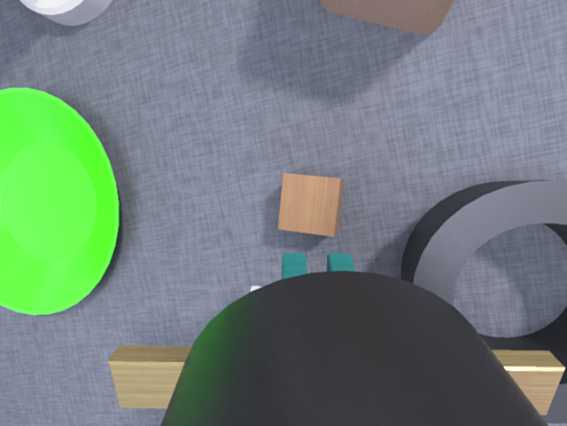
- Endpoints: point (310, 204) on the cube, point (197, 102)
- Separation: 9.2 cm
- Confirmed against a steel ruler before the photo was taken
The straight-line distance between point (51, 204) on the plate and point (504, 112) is 26.1 cm.
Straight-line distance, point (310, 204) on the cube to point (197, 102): 9.2 cm.
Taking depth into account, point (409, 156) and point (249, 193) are 8.6 cm apart.
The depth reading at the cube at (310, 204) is 14.9 cm.
